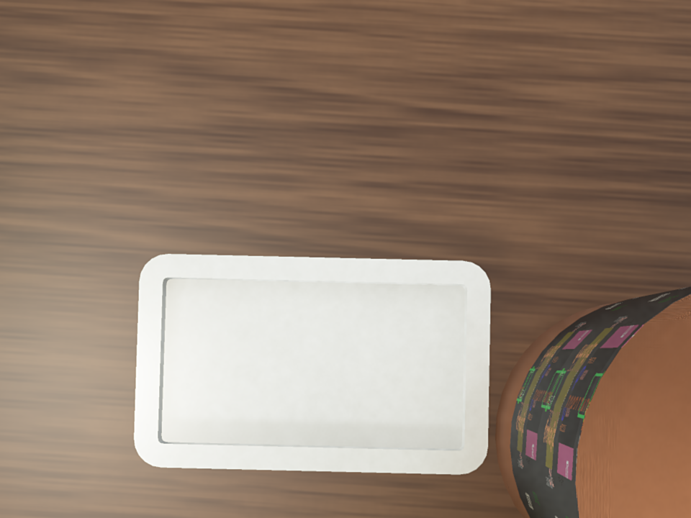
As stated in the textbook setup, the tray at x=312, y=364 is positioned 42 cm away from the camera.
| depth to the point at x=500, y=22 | 43 cm. |
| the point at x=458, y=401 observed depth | 42 cm. |
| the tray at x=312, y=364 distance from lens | 42 cm. |
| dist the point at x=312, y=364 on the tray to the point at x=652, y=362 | 19 cm. |
